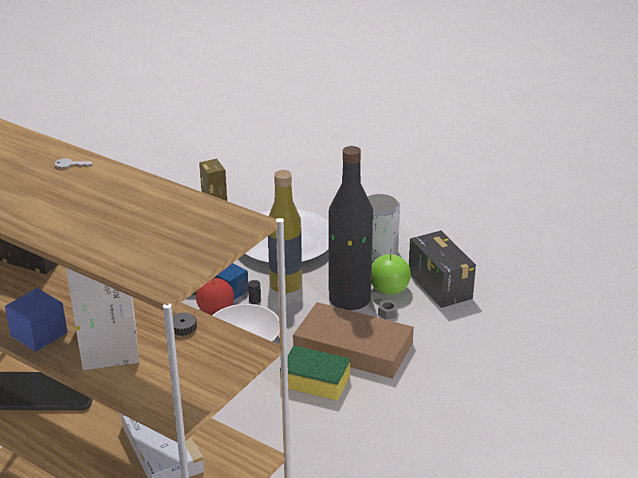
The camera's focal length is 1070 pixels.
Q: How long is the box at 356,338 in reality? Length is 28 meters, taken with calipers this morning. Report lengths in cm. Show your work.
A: 28 meters can't be right, so I'll go by the picture.
Distance from the camera ≈ 177.2 cm
Edge pixels: (299, 326), (406, 353)
Size in pixels = sqrt((406 - 299)^2 + (353 - 326)^2) = 110 px
Physical size = distance from the camera * size in pixels / focal length = 177.2 * 110 / 1070 = 18.2 cm
